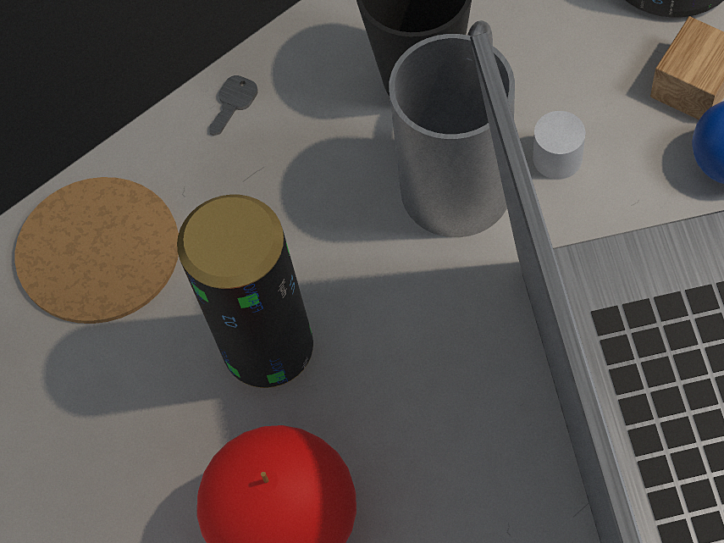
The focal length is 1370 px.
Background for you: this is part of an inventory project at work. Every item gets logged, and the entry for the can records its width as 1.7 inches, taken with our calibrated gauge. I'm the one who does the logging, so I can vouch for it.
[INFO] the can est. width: 1.7 inches
